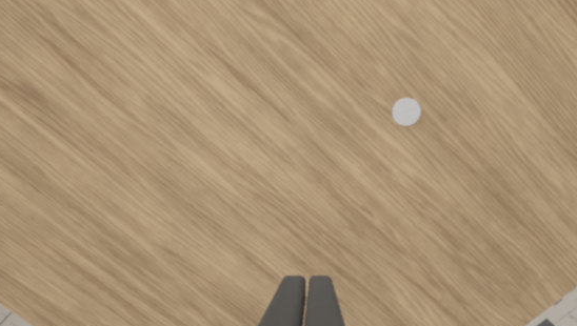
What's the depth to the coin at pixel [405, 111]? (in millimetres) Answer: Around 395 millimetres.
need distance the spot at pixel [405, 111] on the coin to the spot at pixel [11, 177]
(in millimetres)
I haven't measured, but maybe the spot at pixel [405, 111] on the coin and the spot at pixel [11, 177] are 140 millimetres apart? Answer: Around 331 millimetres.
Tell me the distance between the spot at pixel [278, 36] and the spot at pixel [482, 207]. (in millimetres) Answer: Around 224 millimetres.
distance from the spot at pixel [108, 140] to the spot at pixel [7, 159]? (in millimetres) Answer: Around 86 millimetres.
